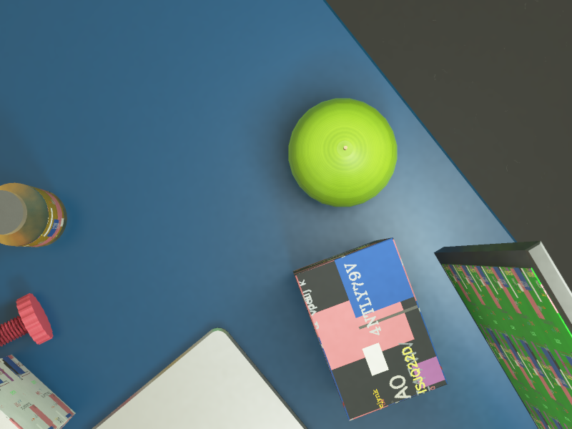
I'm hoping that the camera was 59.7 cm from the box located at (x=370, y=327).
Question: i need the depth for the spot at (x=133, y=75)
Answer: About 100.5 cm.

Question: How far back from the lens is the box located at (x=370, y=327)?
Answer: About 82.9 cm.

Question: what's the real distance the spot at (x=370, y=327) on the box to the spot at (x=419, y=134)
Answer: About 22.7 cm.

